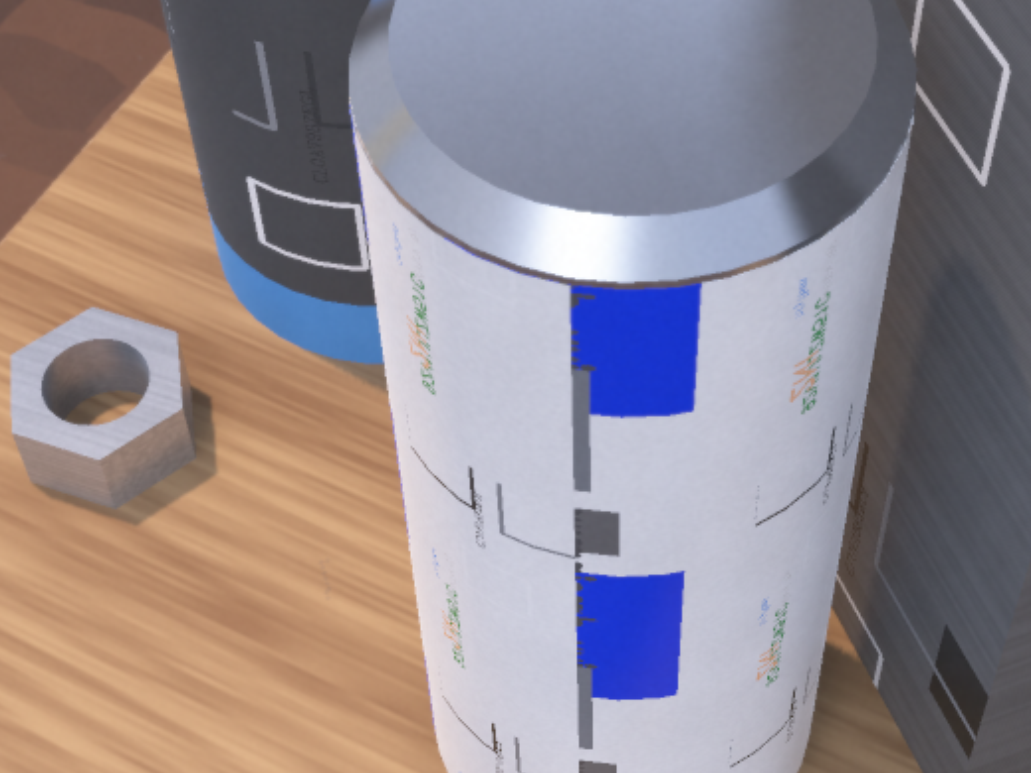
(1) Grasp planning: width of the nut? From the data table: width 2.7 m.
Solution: It looks closer to 2.7 cm, so I'd double-check that 2.7 m.
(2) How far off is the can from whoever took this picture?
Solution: 19 cm.
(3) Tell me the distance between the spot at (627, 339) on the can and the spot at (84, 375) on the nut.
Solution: 16.6 cm.
